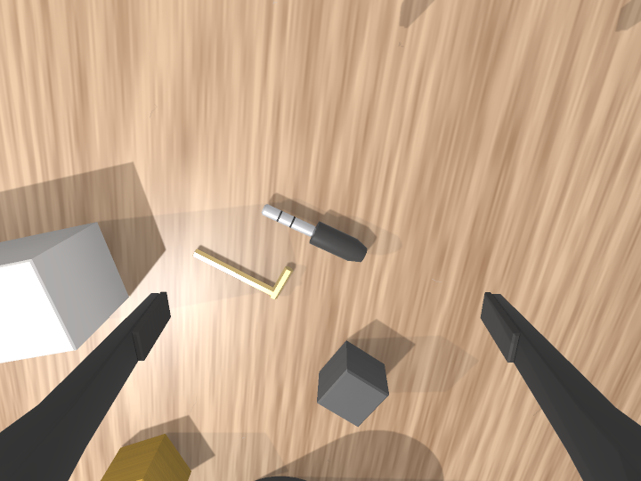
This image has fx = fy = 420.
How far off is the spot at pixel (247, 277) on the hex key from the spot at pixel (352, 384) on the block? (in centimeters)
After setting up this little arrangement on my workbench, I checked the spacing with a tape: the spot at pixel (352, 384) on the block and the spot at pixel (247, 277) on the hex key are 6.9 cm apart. 6.9 cm
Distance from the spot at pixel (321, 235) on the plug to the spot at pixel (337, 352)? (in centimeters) around 6.6 cm
